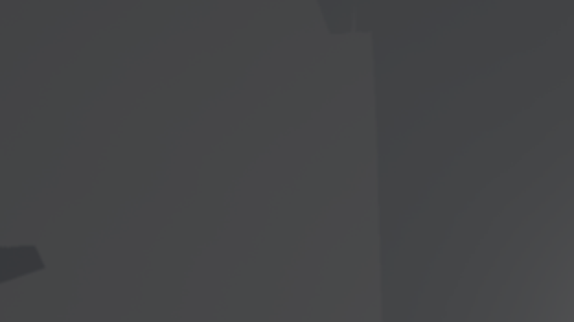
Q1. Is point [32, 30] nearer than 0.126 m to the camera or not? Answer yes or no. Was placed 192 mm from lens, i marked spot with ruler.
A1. no

